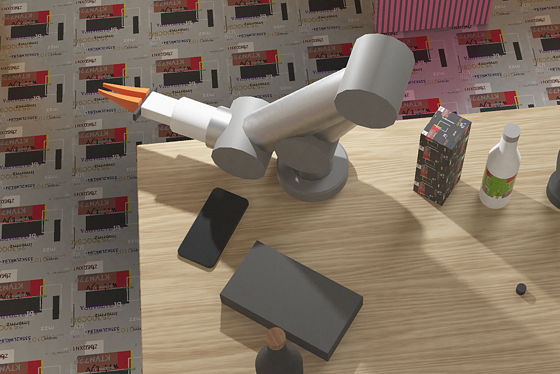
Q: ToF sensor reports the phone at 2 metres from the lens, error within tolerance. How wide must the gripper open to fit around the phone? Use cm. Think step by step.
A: Distance ≈ 200.0 cm (your figure)
Endpoints: (196, 218), (230, 237)
Size in the image = √((230 - 196)² + (237 - 218)²) = 39 px
Focal length ≈ 1060 px
Real size = distance · size in the image / focal length = 200.0 · 39 / 1060 = 7.4 cm
